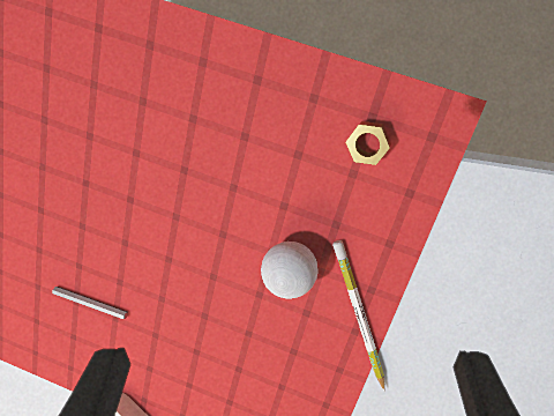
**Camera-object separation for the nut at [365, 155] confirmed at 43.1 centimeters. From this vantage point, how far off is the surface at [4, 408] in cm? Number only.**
75.5

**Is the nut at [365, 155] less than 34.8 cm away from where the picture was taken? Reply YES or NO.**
NO

